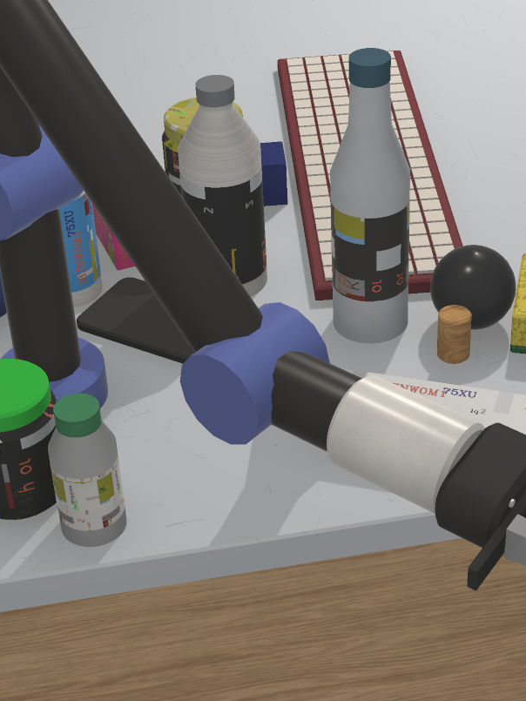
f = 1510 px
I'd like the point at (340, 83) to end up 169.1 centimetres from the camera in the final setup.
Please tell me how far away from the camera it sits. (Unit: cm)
Roughly 152.5 cm
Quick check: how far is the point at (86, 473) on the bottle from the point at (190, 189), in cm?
Roughly 30.6 cm
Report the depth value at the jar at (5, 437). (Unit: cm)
Roughly 99.6 cm
